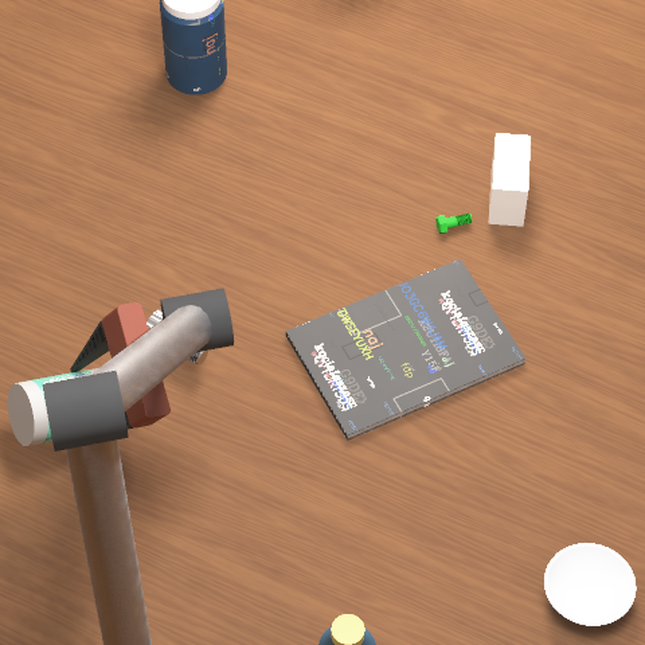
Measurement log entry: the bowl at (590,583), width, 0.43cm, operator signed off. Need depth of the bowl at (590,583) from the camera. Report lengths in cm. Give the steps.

0.43cm can't be right, so I'll go by the picture.
Real size ≈ 8.8 cm
Opposite edges: (544, 584), (634, 584)
Size in the image = 634 - 544 = 90 px
Focal length ≈ 2010 px
Distance from the camera = focal length × real size / size in the image = 2010 × 8.8 / 90 = 196.5 cm
